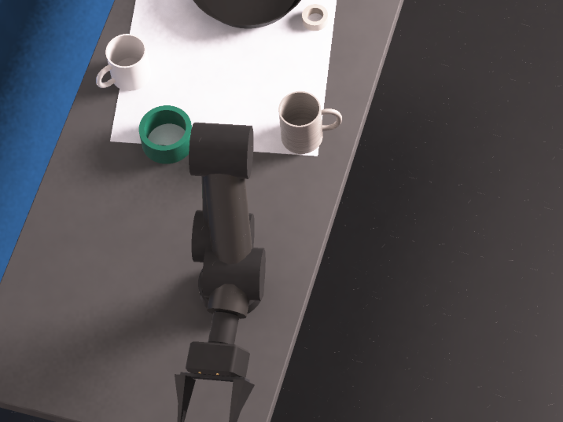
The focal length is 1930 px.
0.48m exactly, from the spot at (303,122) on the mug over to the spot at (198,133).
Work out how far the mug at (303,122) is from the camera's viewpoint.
3.5m
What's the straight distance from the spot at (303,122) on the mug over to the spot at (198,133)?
0.48m
